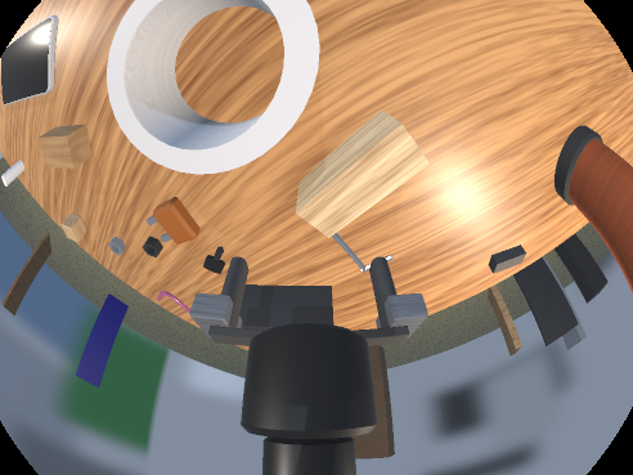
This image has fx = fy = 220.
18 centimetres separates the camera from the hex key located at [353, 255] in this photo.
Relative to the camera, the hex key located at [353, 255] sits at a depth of 18 centimetres.
